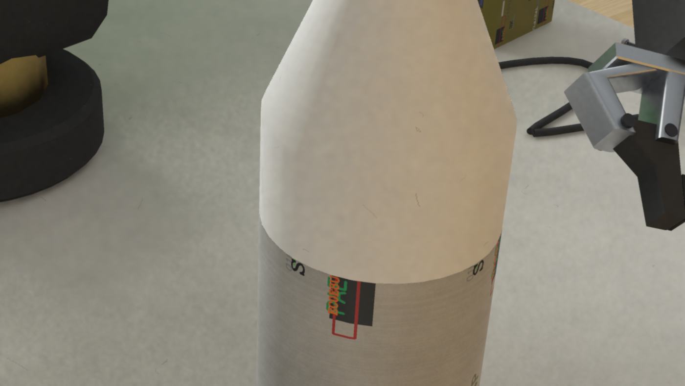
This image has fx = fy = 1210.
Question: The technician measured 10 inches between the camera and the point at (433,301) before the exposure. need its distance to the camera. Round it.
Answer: The z-distance from the camera to the point at (433,301) is 10 inches.

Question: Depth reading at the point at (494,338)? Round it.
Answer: The depth at the point at (494,338) is 16 inches.

